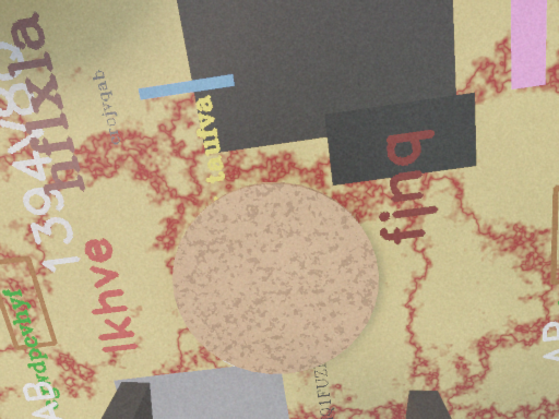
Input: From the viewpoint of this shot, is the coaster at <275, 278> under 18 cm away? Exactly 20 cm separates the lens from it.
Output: No
